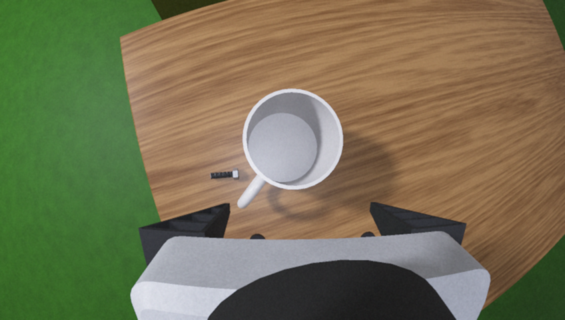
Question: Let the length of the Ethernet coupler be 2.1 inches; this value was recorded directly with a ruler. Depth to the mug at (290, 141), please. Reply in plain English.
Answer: In camera coordinates, the mug at (290, 141) has a depth of 12.9 inches.

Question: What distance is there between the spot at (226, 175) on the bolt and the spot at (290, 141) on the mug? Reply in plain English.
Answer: The Euclidean distance from the spot at (226, 175) on the bolt to the spot at (290, 141) on the mug measures 3.3 inches.

